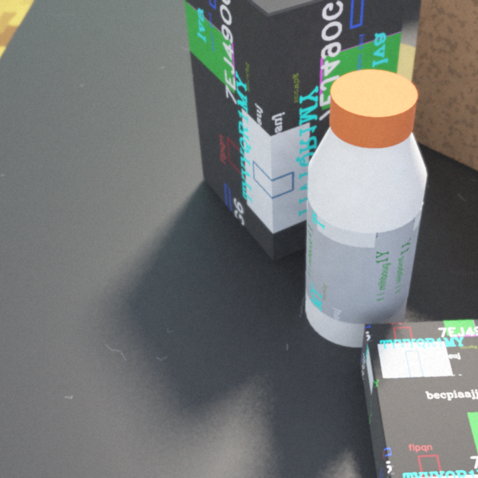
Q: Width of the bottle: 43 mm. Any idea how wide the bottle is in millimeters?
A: 43 mm wide.
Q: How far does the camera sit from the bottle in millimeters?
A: That's 264 mm.
